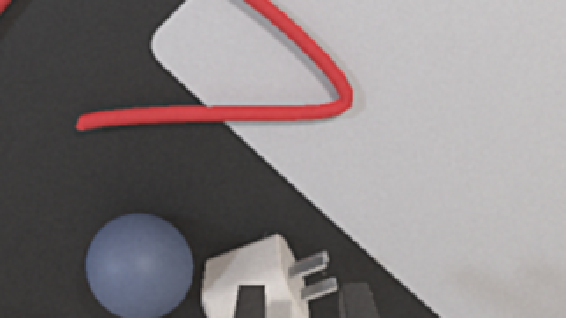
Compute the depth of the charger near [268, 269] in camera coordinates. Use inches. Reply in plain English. Maybe 8.2 inches.
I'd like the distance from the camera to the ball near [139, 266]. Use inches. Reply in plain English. The camera is 7.5 inches from the ball near [139, 266].
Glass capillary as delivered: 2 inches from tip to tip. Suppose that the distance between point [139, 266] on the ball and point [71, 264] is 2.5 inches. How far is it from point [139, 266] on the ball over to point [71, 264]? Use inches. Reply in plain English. Using the given value, 2.5 inches.
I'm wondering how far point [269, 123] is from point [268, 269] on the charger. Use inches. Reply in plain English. Straight line: 2.2 inches.
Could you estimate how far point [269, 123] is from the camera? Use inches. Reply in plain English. 8.1 inches from the camera.
